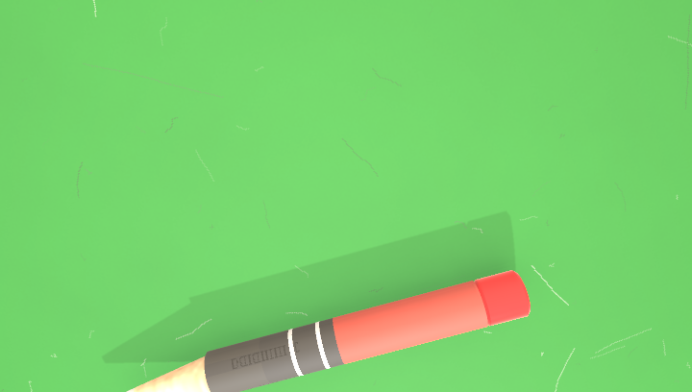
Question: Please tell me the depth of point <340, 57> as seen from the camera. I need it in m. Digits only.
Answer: 0.155

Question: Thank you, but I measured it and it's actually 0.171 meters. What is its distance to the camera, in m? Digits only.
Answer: 0.171

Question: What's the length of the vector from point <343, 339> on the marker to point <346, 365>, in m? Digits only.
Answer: 0.027

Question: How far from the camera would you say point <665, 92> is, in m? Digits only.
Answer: 0.182

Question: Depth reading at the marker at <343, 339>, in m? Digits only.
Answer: 0.188

